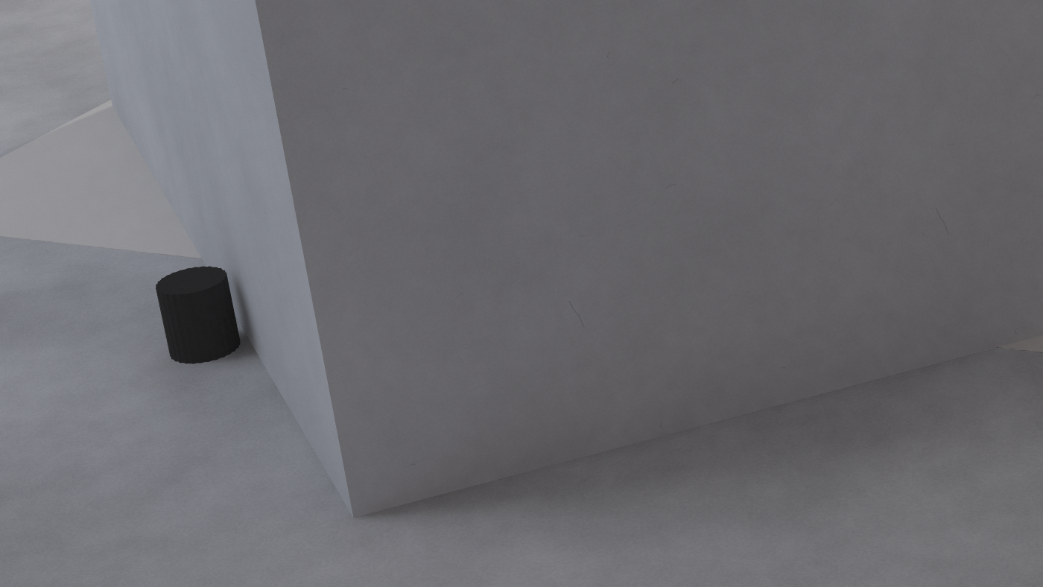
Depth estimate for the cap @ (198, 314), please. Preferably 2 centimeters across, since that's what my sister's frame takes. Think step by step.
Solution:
Real span: about 2.1 cm
Opposite edges: (163, 322), (233, 308)
Span in the image = sqrt((233 - 163)^2 + (322 - 308)^2) = 71 px
Focal length: about 2870 px
Distance from the camera = focal length * real span / span in the image = 2870 * 2.1 / 71 = 84.9 cm
